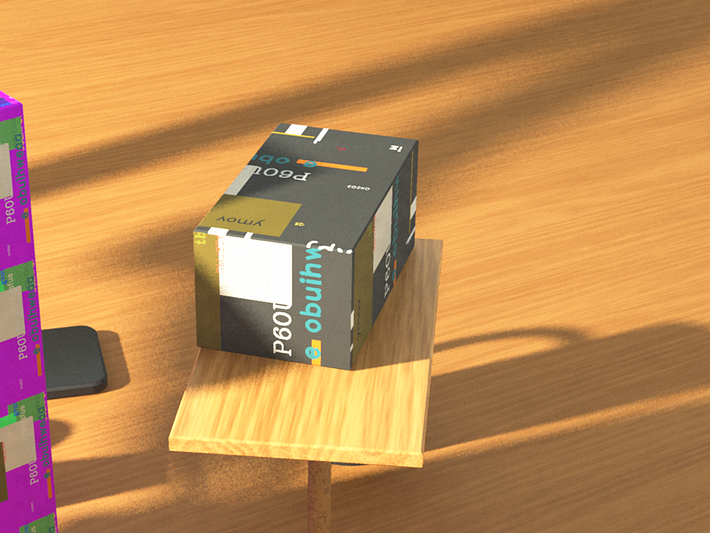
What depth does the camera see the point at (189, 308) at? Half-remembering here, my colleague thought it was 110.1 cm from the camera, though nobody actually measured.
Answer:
109.5 cm
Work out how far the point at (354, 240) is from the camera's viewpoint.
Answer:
70.7 cm
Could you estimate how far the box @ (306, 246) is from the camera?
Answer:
70.3 cm
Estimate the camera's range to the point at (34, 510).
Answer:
79.1 cm
